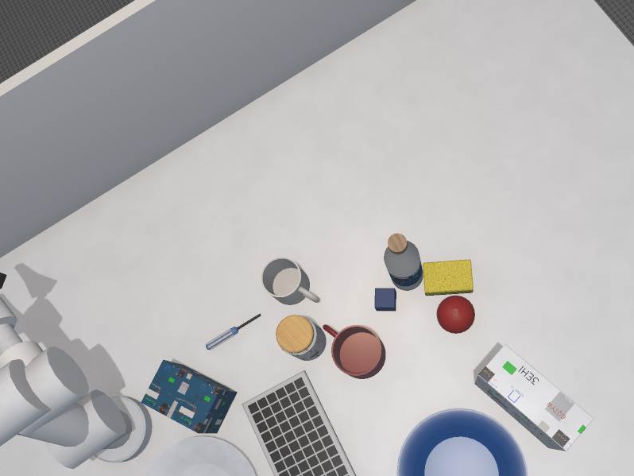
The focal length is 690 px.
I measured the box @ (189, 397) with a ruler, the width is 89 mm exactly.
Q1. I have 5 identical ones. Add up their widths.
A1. 445 mm

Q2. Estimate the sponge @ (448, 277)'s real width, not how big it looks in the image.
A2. Approximately 59 mm

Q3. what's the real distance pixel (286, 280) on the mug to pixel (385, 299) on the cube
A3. Approximately 200 mm

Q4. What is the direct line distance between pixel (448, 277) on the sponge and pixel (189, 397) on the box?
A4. Approximately 500 mm

